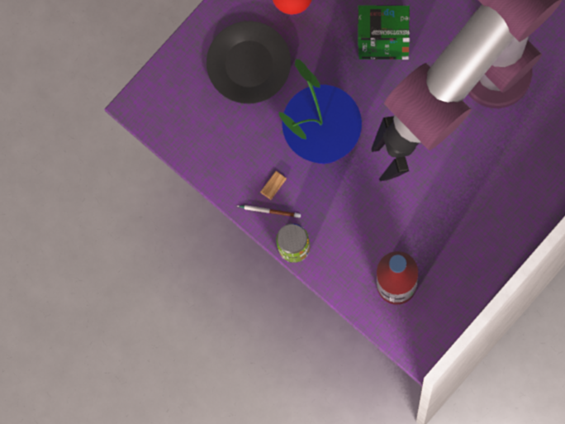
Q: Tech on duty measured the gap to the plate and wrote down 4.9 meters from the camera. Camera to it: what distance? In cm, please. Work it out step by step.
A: Depth ≈ 490.0 cm, as given
So the depth is 490.0 cm.
